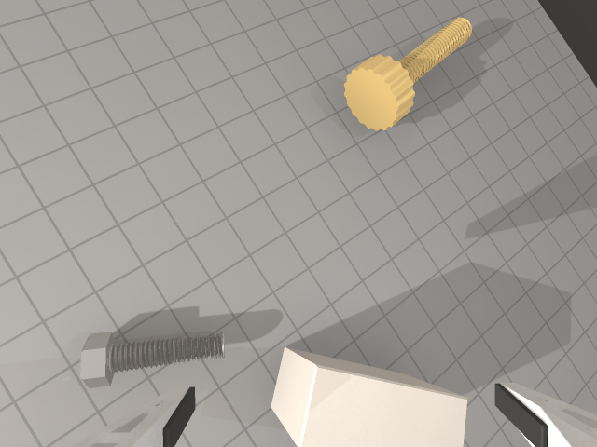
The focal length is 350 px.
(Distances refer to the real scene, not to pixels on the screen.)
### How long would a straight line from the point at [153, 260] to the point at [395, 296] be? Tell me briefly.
I get 13.1cm.

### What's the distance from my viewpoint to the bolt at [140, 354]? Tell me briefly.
Depth: 14.8cm.

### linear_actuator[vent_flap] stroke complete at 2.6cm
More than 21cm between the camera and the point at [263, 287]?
no

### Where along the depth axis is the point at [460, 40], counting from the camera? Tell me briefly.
I'd say 22.1cm.

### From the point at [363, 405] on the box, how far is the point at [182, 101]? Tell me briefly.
Straight line: 16.9cm.

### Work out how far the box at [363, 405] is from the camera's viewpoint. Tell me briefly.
Roughly 13.1cm from the viewpoint.

